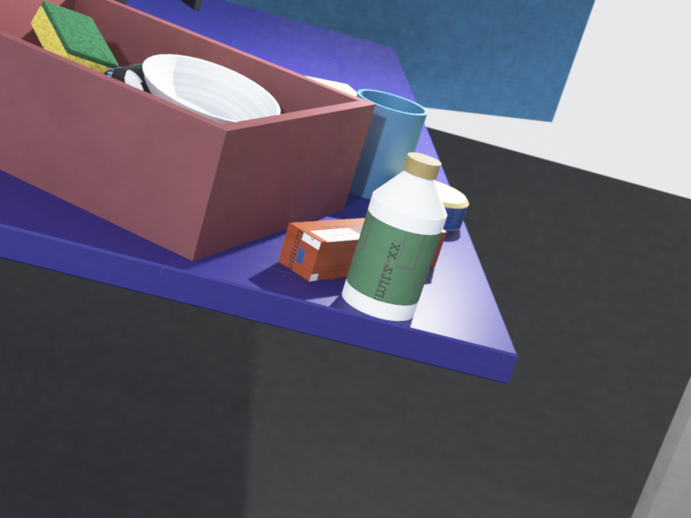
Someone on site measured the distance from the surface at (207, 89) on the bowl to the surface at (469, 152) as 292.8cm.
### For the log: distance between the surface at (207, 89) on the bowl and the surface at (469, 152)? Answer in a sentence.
A string stretched from the surface at (207, 89) on the bowl to the surface at (469, 152) would measure 292.8cm.

